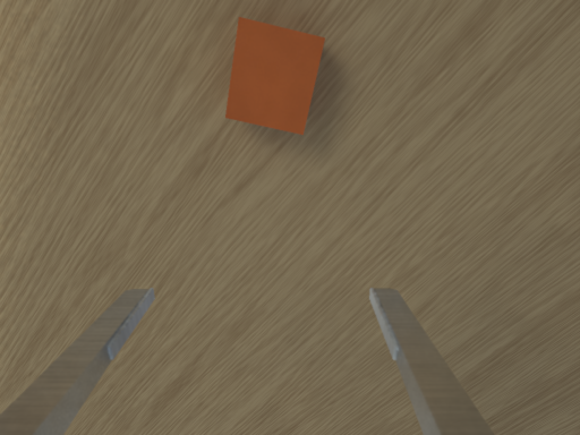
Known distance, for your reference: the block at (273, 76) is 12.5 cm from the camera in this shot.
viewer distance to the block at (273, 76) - 12.5 cm
